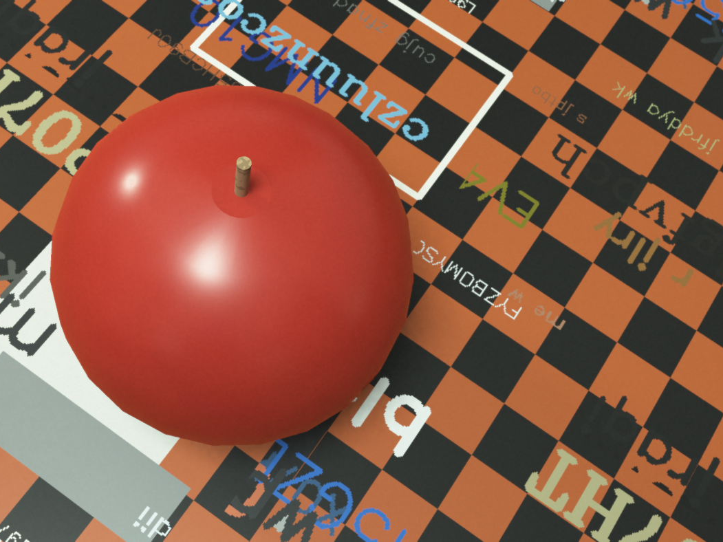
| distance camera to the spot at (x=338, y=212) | 18 cm |
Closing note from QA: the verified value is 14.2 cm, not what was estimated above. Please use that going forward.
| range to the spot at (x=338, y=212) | 14.2 cm |
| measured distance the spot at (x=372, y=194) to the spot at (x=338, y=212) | 0.8 cm |
